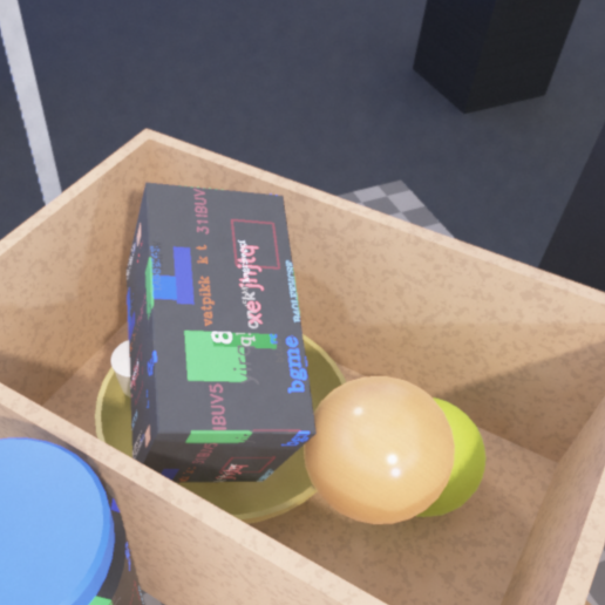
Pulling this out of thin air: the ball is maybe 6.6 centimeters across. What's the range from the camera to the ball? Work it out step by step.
Physical span ≈ 5.9 cm
Edge pixels: (316, 429), (450, 472)
Apparent span = √((450 − 316)² + (472 − 429)²) = 141 px
Focal length ≈ 680 px
Depth = focal length × physical span / apparent span = 680 × 5.9 / 141 = 28.5 cm
